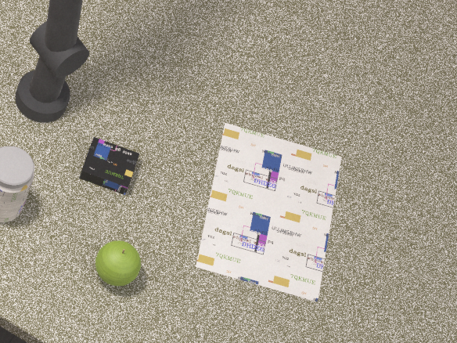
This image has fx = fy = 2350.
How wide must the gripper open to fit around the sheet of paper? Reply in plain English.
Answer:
I'd put it at 21 centimeters.
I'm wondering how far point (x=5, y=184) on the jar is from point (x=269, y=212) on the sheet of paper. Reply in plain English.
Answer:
The distance is about 49 centimeters.
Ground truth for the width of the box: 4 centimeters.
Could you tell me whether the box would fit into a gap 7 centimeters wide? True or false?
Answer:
True.
